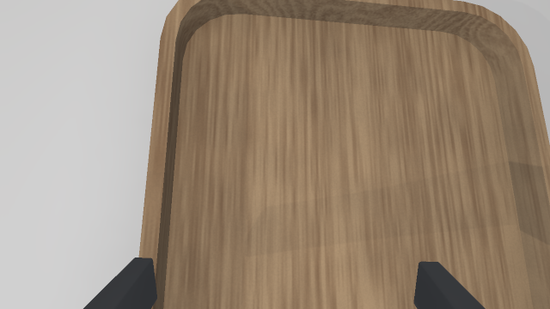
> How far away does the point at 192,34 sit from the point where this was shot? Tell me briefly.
0.137 metres or so.
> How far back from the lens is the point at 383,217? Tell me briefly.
0.13 metres or so.
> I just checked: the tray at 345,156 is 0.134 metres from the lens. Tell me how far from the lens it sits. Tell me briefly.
Depth: 0.134 metres.
